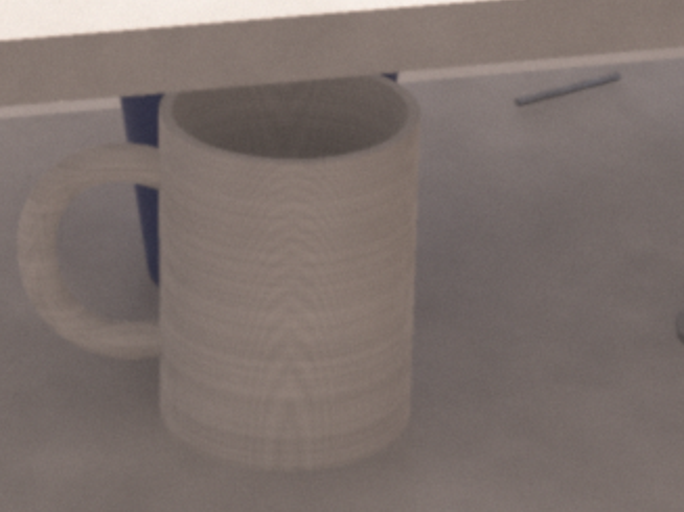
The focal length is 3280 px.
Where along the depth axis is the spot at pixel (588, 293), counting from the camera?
Approximately 93.5 centimetres.

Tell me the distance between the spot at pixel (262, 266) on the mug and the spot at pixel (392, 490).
Approximately 6.8 centimetres.

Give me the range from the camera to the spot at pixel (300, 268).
Approximately 81.5 centimetres.

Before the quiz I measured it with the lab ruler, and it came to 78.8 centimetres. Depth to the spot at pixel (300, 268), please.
78.8 centimetres.

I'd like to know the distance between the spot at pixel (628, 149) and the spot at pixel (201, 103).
Approximately 20.8 centimetres.

